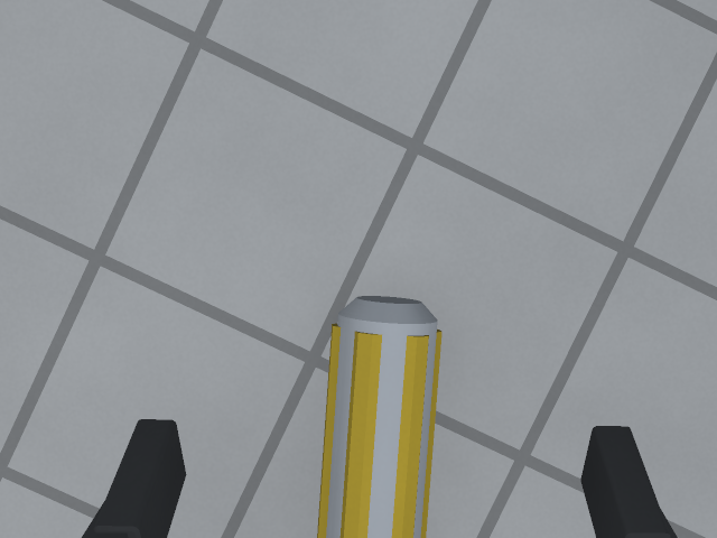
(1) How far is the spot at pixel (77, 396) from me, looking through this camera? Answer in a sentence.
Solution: The spot at pixel (77, 396) sits 14.2 cm from the camera.
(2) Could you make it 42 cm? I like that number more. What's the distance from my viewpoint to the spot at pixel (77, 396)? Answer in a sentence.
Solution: The spot at pixel (77, 396) is at a depth of 14.2 cm.
